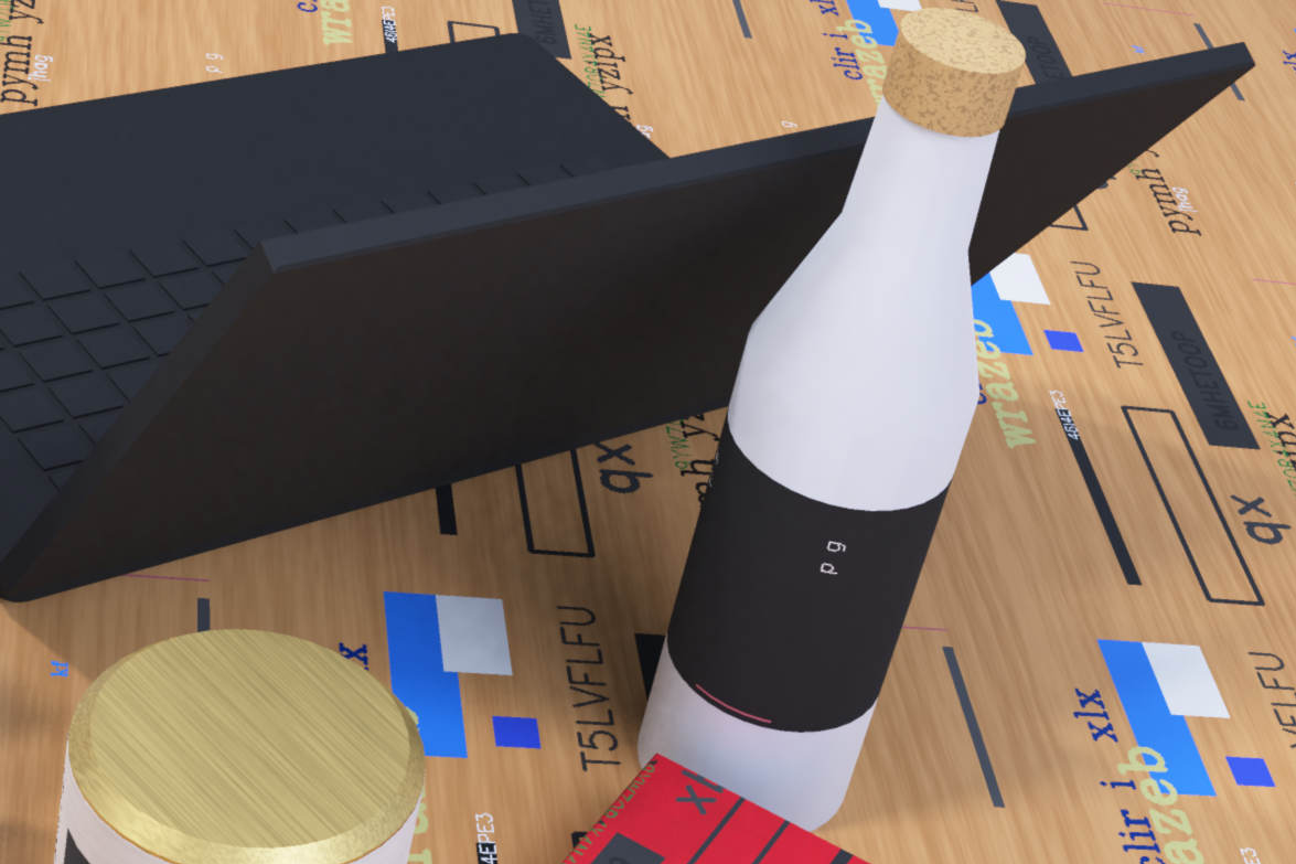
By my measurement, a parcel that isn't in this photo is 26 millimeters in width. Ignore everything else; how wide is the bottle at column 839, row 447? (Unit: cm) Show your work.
Distance ~ 67.7 cm
Edge pixels: (738, 372), (962, 446)
Apparent size = sqrt((962 - 738)**2 + (446 - 372)**2) = 236 px
Focal length ~ 2730 px
True size = distance * apparent size / focal length = 67.7 * 236 / 2730 = 5.9 cm
